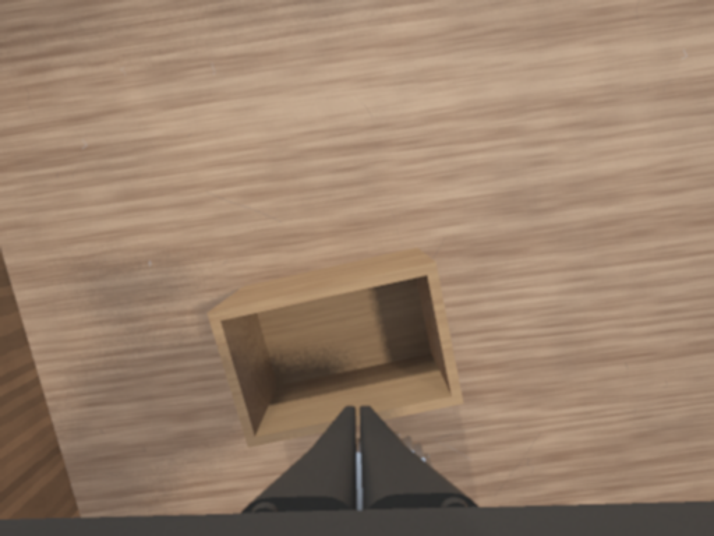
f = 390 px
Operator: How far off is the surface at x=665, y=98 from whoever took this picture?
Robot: Depth: 203 mm.
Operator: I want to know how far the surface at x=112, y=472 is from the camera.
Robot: I'd say 243 mm.
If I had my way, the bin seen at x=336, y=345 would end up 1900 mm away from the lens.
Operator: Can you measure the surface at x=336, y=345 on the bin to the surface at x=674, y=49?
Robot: Estimated: 237 mm.
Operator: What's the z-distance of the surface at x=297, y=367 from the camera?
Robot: 227 mm, roughly.
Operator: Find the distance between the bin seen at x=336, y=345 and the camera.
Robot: That's 224 mm.
